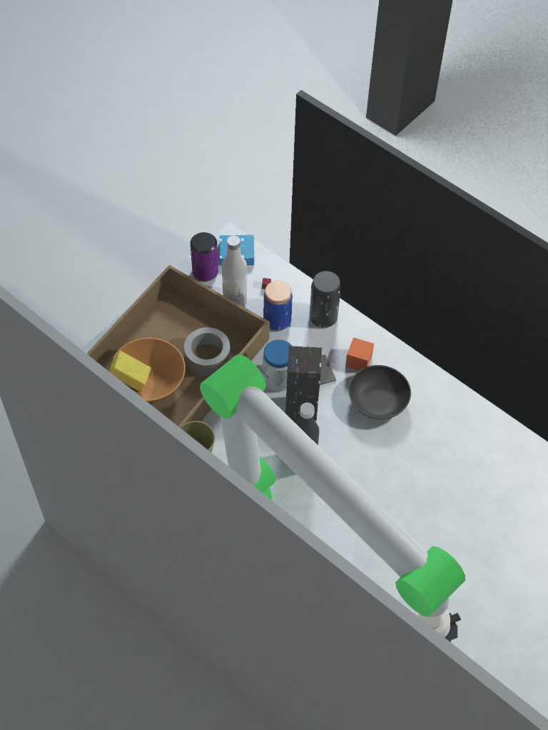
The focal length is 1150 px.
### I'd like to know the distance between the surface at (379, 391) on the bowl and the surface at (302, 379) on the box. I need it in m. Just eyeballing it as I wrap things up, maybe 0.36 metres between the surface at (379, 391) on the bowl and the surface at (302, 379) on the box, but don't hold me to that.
0.28 m

